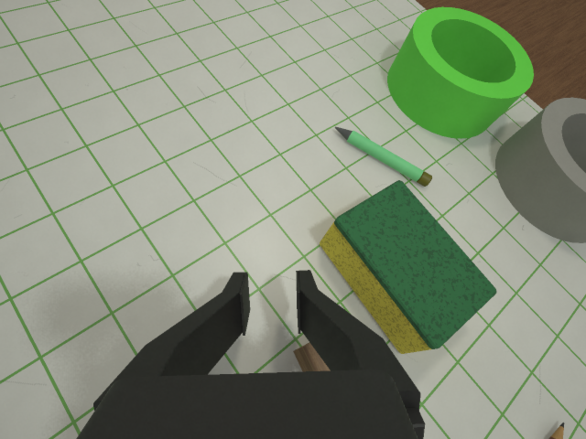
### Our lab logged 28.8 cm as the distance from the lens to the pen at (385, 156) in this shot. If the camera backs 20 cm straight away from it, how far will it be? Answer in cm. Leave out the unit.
48.8

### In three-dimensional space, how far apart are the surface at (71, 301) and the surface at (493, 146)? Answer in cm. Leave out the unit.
37.9

